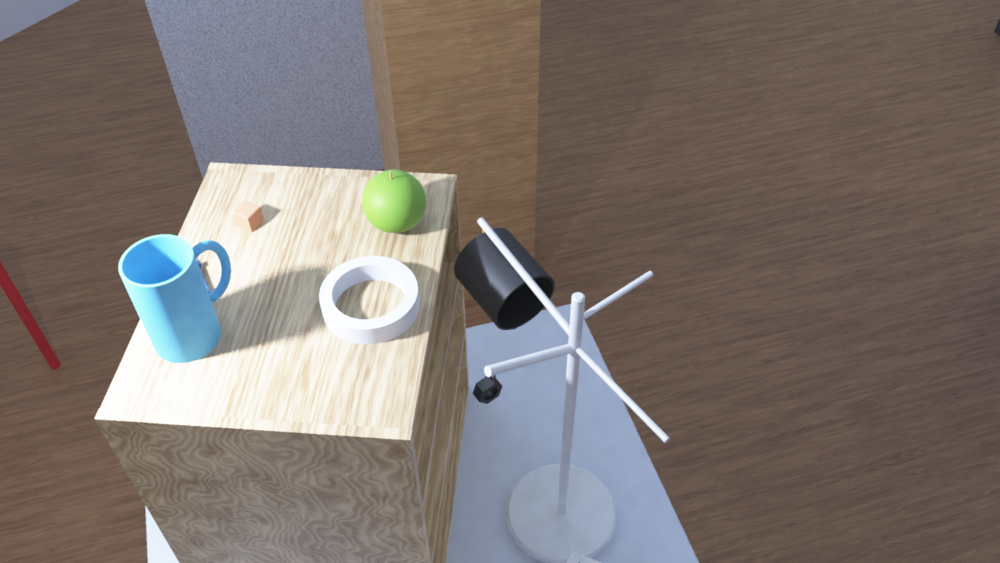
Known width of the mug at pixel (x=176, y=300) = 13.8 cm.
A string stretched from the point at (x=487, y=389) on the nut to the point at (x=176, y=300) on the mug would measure 41.2 cm.
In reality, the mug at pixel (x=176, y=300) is 13.8 cm wide.
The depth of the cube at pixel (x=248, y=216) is 134.8 cm.
